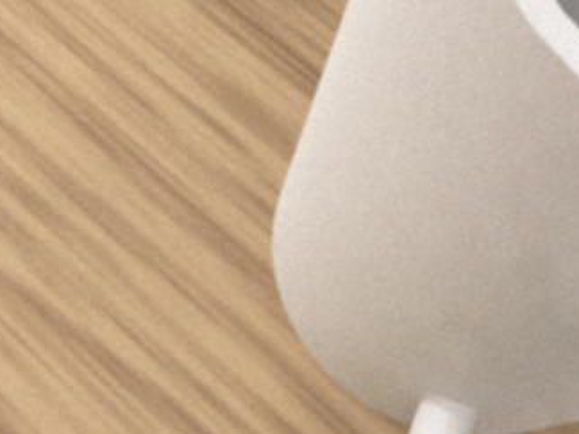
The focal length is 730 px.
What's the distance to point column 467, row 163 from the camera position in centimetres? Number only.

8.2

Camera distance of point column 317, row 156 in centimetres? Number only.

12.6

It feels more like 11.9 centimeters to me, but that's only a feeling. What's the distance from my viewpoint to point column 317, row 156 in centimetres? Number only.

12.6

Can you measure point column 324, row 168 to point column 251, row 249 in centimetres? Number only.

5.9

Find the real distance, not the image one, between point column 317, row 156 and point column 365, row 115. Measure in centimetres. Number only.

2.7

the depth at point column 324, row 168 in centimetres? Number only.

12.1

